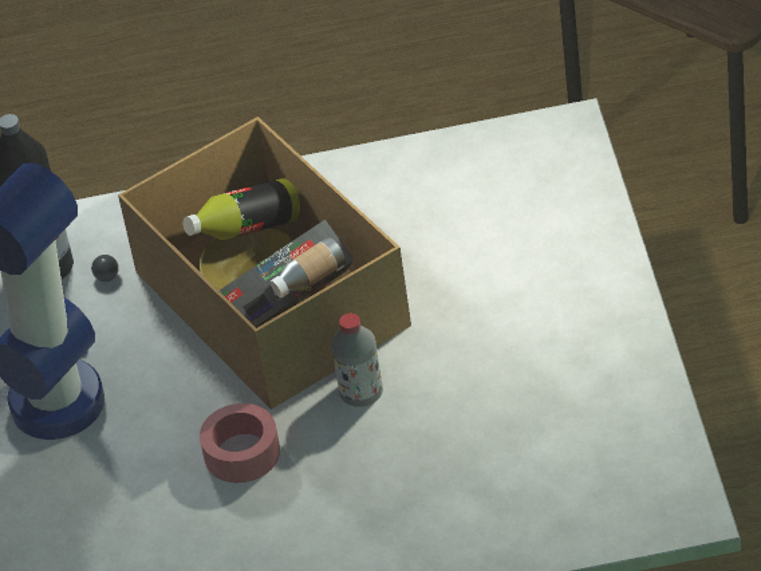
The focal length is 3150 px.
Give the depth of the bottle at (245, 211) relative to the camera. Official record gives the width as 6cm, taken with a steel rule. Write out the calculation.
True span ~ 6.0 cm (from the question)
Edges: (235, 190), (246, 233)
Span in pixels = sqrt((246 - 235)**2 + (233 - 190)**2) = 44 px
Distance from the camera = focal length * true span / span in pixels = 3150 * 6.0 / 44 = 429.5 cm
